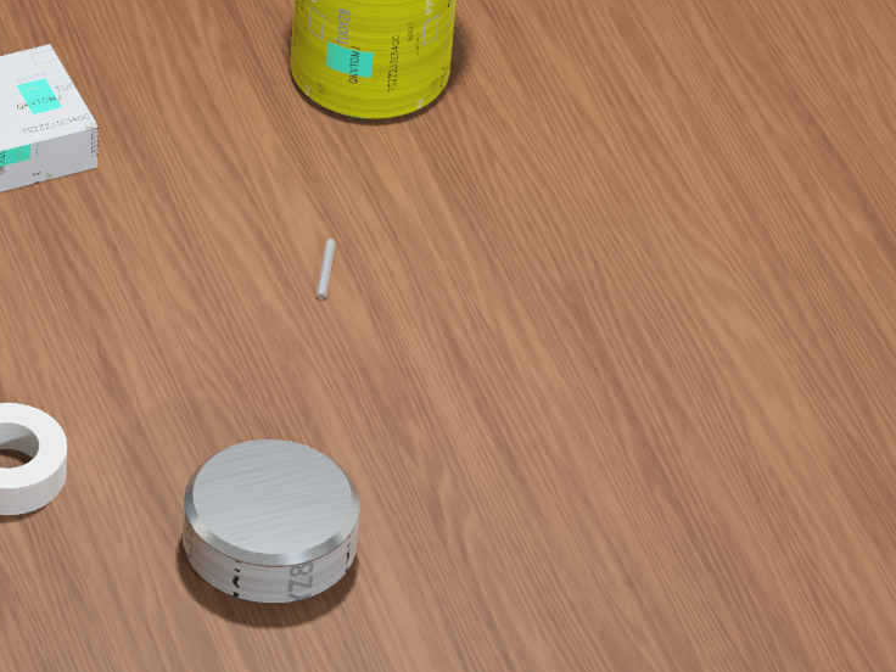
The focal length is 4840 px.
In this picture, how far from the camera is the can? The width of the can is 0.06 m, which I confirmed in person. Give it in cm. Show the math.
True size ≈ 6.0 cm (as stated)
Endpoints: (183, 521), (358, 521)
Size in the image = 358 - 183 = 175 px
Depth = focal length × true size / size in the image = 4840 × 6.0 / 175 = 165.9 cm
